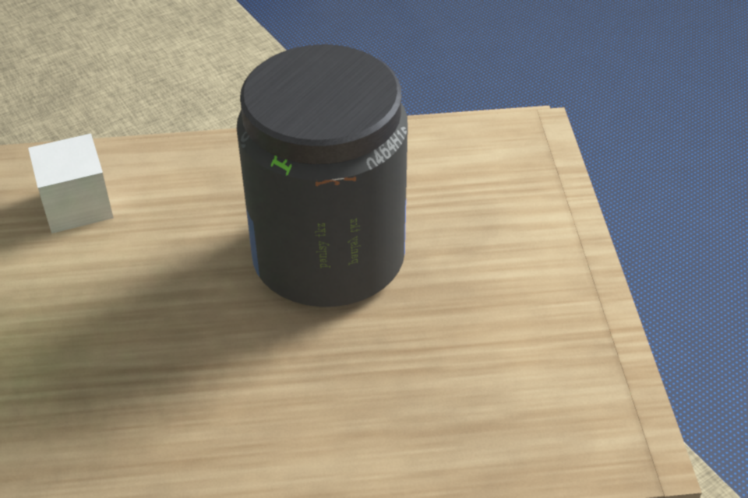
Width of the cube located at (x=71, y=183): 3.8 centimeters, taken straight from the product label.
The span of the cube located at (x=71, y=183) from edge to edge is 3.8 centimeters.
